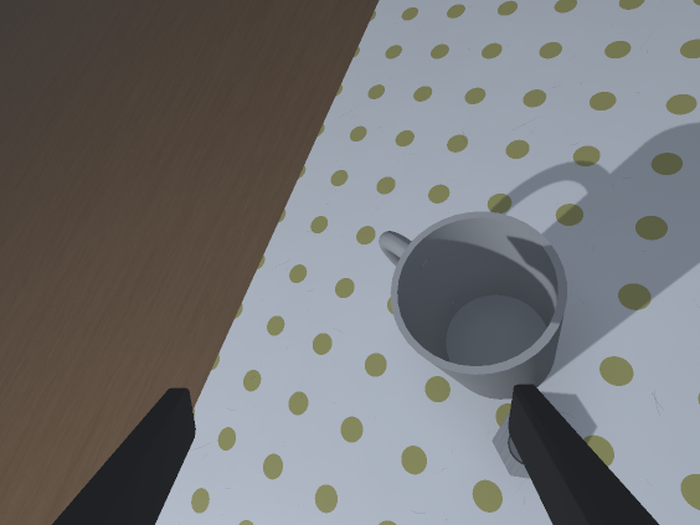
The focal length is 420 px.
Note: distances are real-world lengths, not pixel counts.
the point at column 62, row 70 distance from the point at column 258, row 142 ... 1.53 m
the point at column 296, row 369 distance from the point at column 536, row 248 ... 0.2 m
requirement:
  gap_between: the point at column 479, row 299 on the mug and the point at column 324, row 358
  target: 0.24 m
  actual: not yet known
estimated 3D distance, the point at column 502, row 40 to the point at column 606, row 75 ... 0.09 m
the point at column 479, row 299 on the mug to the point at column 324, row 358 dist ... 0.12 m
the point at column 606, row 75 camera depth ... 0.3 m
